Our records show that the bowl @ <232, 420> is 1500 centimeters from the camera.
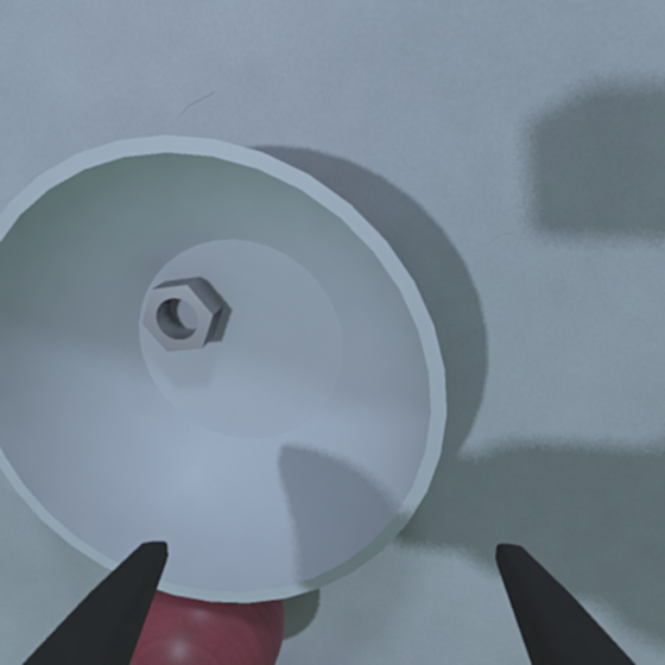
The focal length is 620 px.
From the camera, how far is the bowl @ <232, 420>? It looks closer to 16.6 centimeters, so I'd double-check that 1500 centimeters.
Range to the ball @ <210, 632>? ~14.8 centimeters
